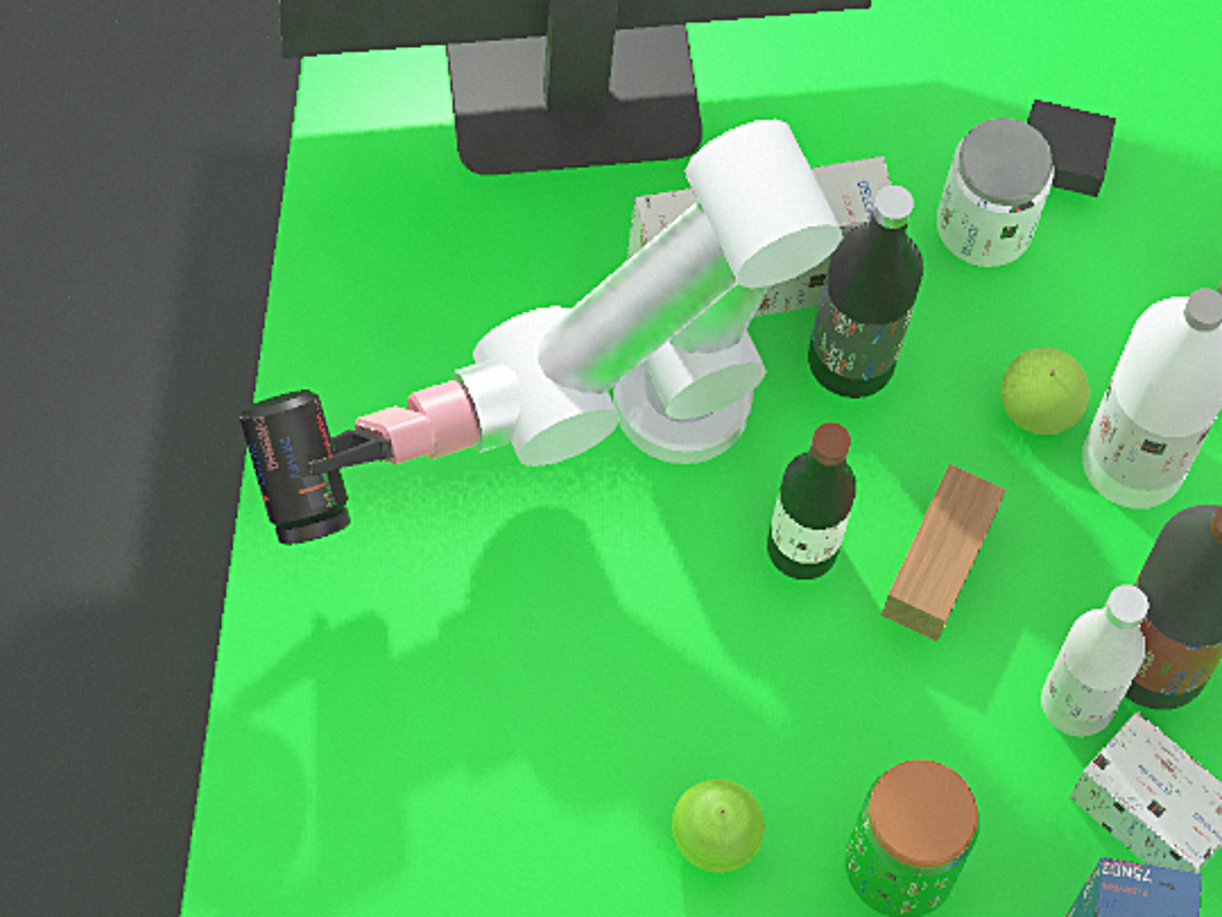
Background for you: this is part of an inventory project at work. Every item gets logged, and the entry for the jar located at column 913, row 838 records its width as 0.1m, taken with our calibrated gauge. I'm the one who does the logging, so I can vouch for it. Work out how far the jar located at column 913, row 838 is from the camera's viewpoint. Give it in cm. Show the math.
Real size ≈ 10.0 cm, as given
Edges: (860, 815), (965, 863)
Size in the image = sqrt((965 - 860)^2 + (863 - 815)^2) = 115 px
Focal length ≈ 3530 px
Distance = focal length * real size / size in the image = 3530 * 10.0 / 115 = 307.0 cm
